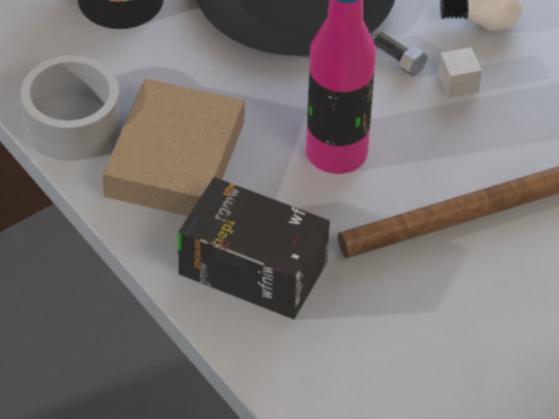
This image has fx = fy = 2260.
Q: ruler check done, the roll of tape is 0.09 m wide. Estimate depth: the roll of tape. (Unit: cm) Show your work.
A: Physical span ≈ 9.0 cm (as stated)
Opposite edges: (22, 109), (118, 106)
Span in pixels = sqrt((118 - 22)^2 + (109 - 106)^2) = 96 px
Distance from the camera = focal length * physical span / span in pixels = 2260 * 9.0 / 96 = 211.9 cm
